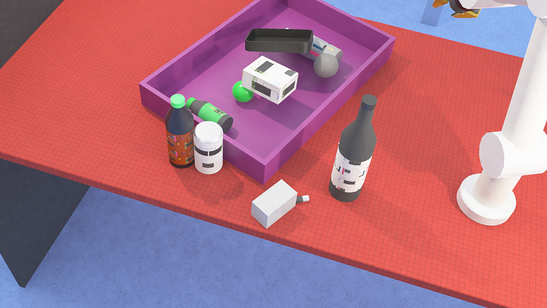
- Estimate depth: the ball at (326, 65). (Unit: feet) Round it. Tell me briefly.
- The camera sees the ball at (326, 65) at a depth of 5 feet.
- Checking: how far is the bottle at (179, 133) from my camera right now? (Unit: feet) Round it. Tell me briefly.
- Relative to the camera, the bottle at (179, 133) sits at a depth of 4 feet.
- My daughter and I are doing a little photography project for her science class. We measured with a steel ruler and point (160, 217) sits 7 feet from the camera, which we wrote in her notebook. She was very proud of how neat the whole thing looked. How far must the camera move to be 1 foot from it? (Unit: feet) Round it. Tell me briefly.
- Going by the figure you gave, it's 6 feet.
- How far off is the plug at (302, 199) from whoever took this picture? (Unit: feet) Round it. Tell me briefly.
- Relative to the camera, the plug at (302, 199) sits at a depth of 4 feet.
